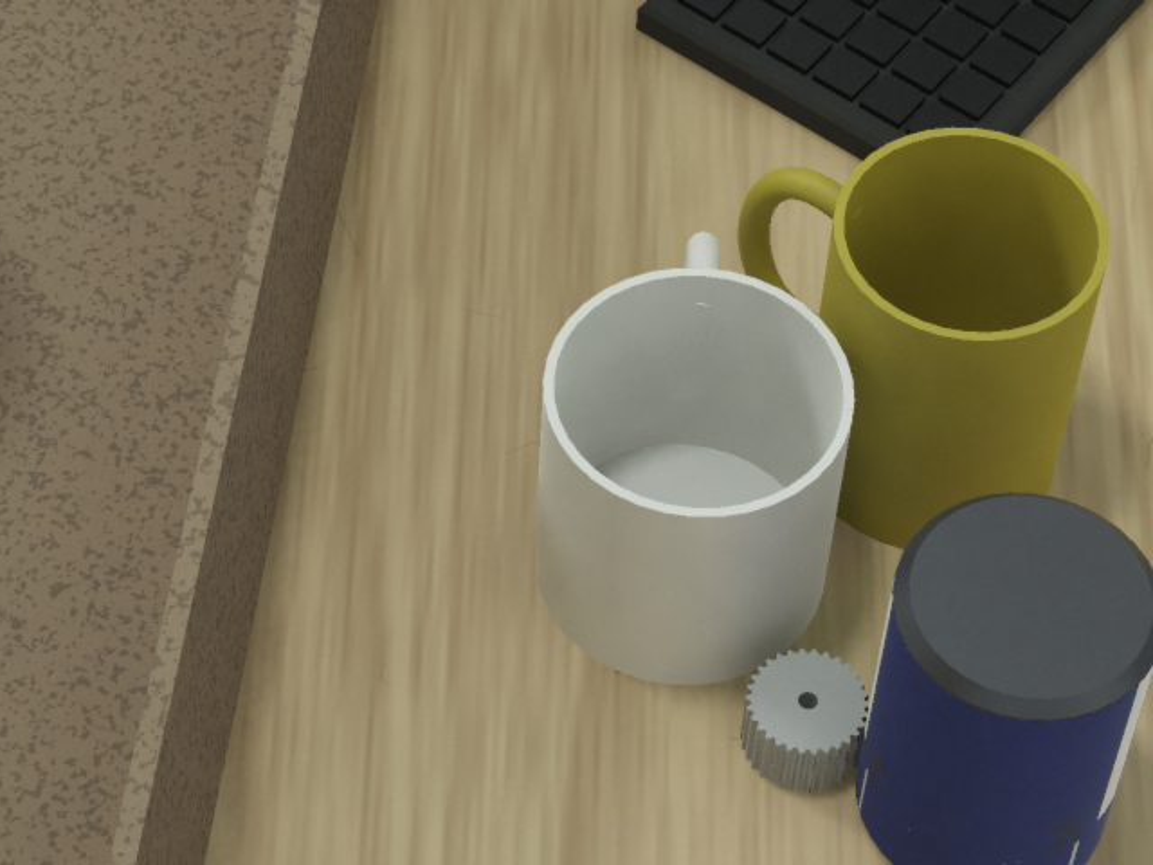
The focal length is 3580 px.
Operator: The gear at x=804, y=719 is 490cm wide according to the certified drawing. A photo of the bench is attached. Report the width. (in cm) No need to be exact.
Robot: Roughly 3cm. The 490cm figure must have the wrong number or unit.
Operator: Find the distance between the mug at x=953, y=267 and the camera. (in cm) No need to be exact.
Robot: 112cm
